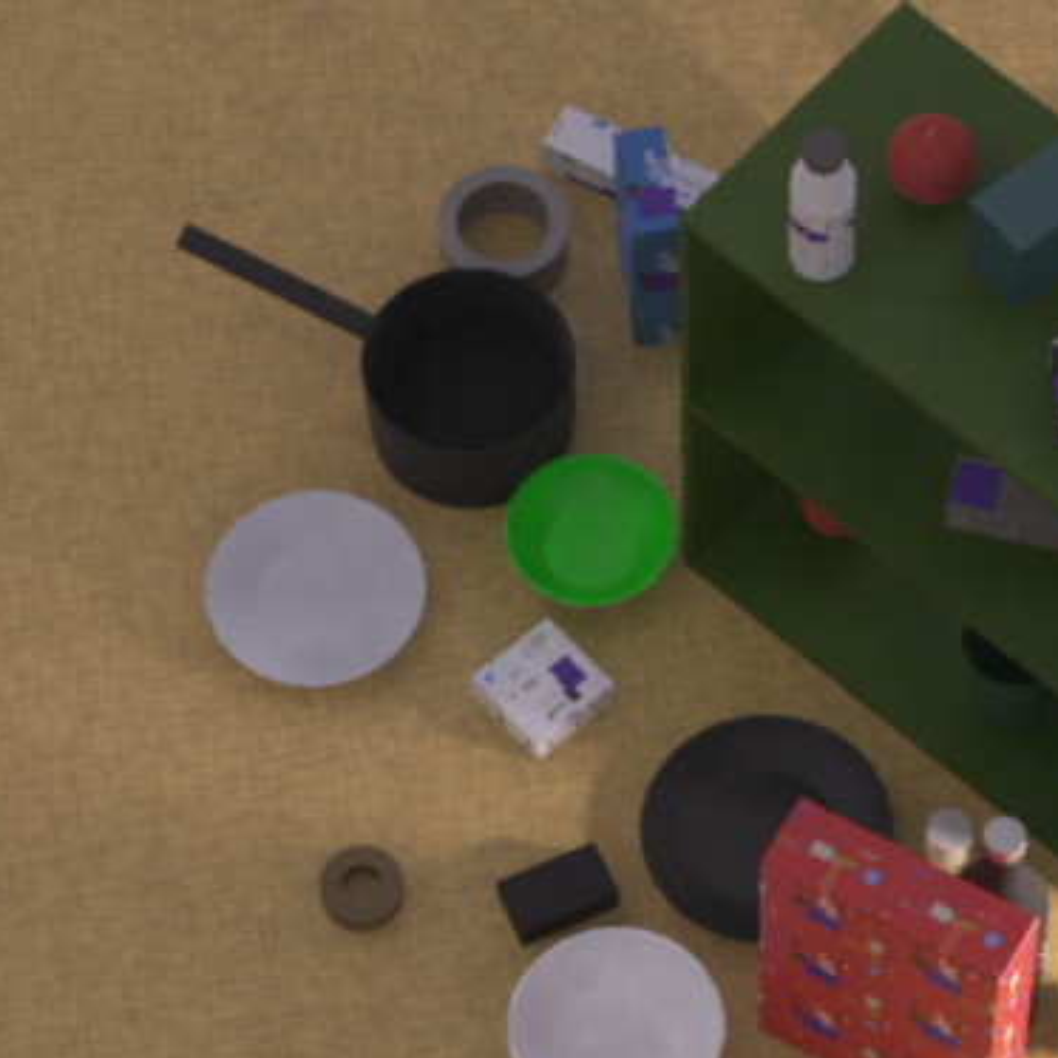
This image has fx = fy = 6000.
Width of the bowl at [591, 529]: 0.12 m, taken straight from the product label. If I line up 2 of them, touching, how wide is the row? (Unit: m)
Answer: 0.24 m
